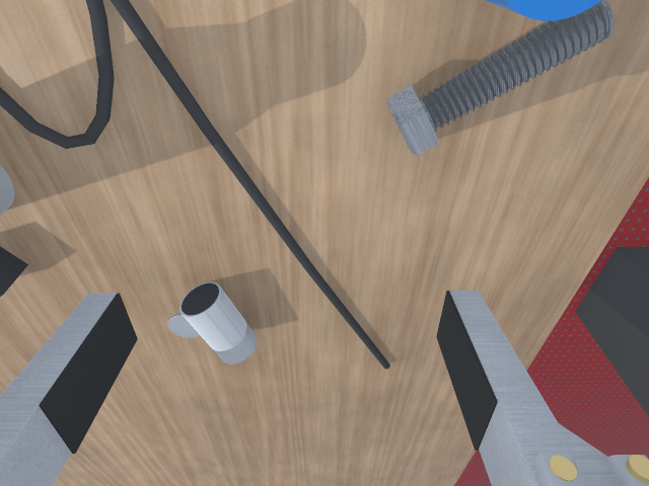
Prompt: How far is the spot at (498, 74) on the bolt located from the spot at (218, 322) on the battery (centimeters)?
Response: 18.1 cm

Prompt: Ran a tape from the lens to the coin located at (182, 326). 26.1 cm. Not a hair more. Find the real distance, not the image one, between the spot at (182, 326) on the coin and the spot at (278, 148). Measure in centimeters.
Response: 15.2 cm

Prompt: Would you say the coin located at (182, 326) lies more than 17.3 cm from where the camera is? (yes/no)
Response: Yes

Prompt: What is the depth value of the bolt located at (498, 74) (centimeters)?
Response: 14.3 cm

